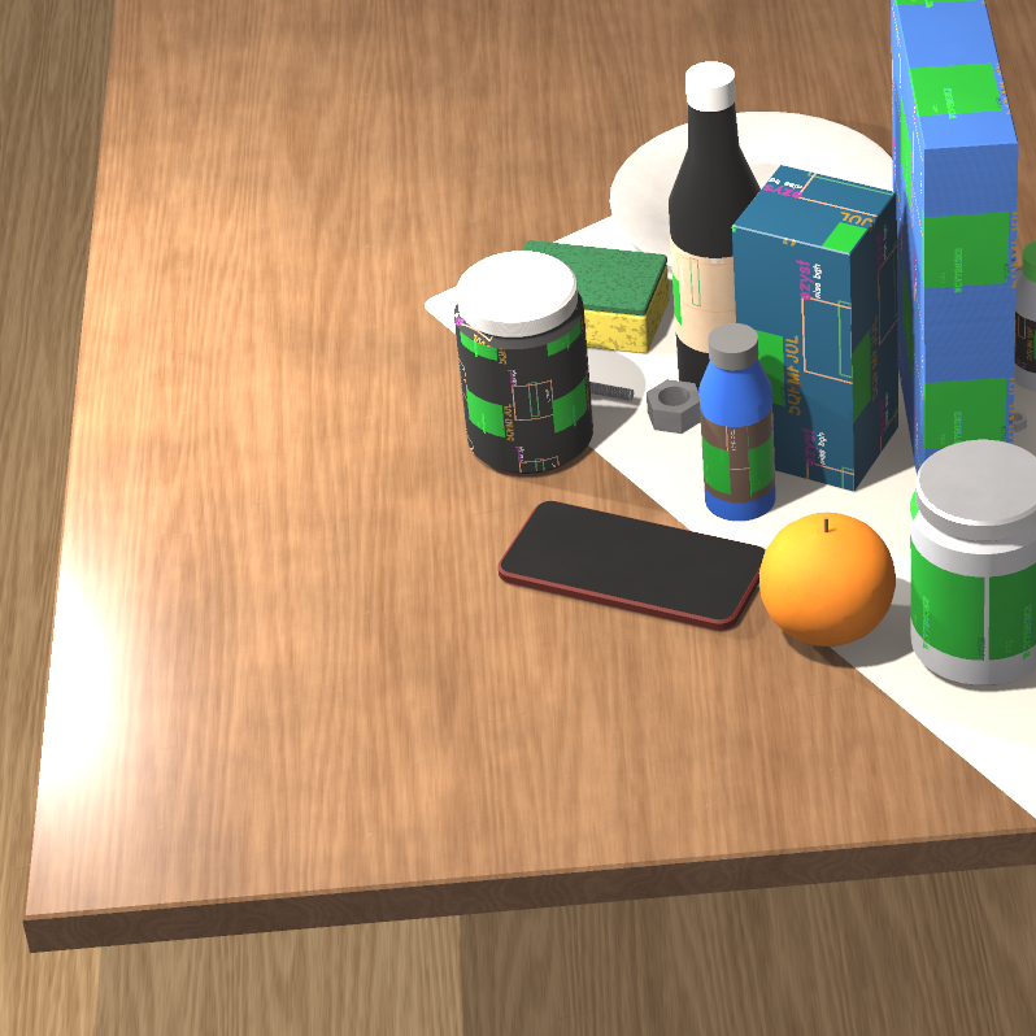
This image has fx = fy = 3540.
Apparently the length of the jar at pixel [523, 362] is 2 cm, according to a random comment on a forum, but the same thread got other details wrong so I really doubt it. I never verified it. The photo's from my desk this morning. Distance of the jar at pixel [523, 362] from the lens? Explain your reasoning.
Physical span ~ 13.9 cm
Opposite edges: (514, 252), (532, 473)
Span in the image = sqrt((532 - 514)**2 + (473 - 252)**2) = 222 px
Depth = focal length * physical span / span in the image = 3540 * 13.9 / 222 = 221.6 cm
